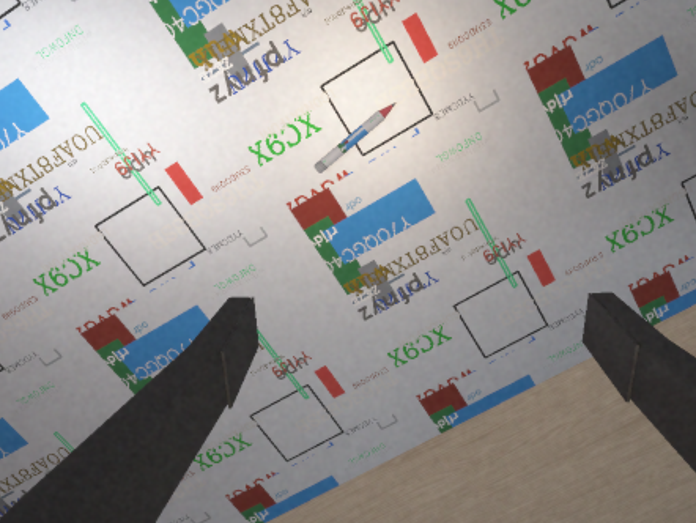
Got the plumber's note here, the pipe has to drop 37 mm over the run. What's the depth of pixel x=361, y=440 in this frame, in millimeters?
505 mm
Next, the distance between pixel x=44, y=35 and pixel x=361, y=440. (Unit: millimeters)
455 mm
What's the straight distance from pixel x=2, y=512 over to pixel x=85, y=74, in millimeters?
465 mm
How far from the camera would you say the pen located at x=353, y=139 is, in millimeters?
383 mm
